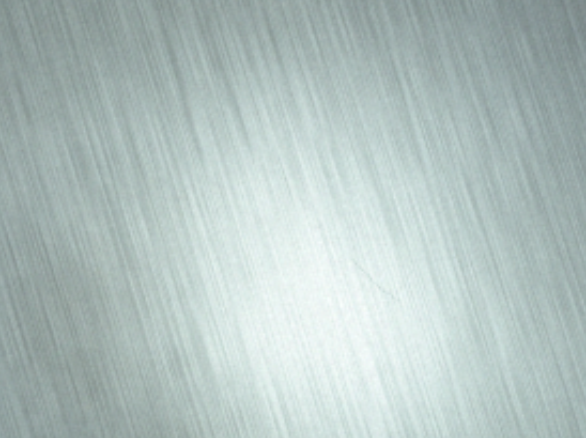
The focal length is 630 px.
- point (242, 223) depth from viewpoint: 7.5 inches
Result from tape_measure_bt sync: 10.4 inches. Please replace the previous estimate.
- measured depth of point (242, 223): 10.4 inches
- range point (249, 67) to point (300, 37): 1 inch
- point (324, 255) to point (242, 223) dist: 1.5 inches
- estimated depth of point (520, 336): 10.7 inches
